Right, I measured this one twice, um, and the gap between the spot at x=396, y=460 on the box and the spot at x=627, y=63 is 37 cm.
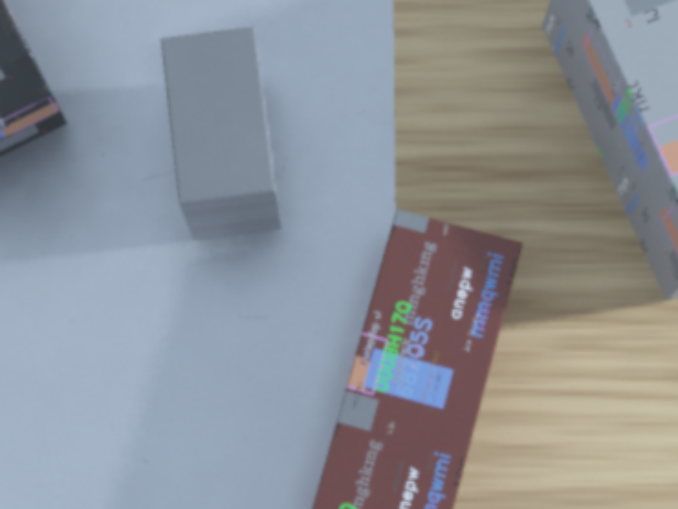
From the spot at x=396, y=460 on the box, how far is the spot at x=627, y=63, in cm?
37
